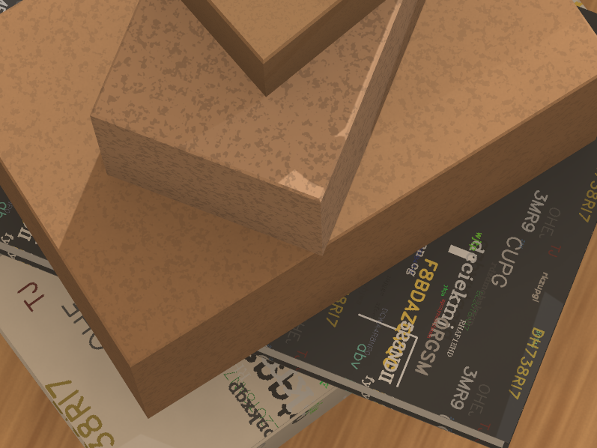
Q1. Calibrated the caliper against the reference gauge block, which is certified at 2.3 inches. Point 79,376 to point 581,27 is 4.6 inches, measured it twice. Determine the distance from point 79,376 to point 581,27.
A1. 4.6 inches

